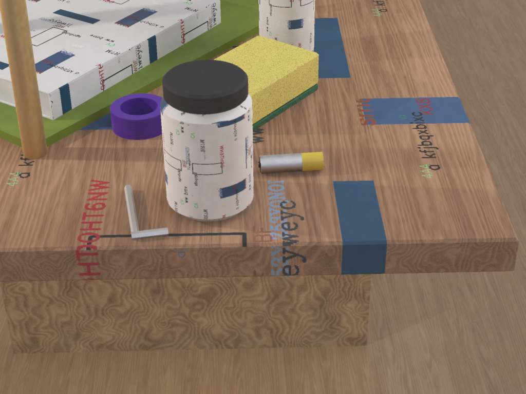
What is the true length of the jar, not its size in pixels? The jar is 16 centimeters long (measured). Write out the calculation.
Real size = 16.0 cm (from the question)
No estimate is needed, so the answer is 16.0 cm.
